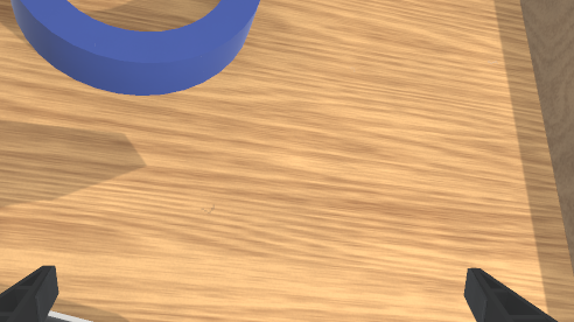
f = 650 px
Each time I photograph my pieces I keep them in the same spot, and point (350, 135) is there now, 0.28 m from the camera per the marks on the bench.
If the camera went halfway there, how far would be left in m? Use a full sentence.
That comes to 0.14 m.
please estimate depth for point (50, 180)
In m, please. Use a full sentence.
The distance from the camera to point (50, 180) is 0.24 m.
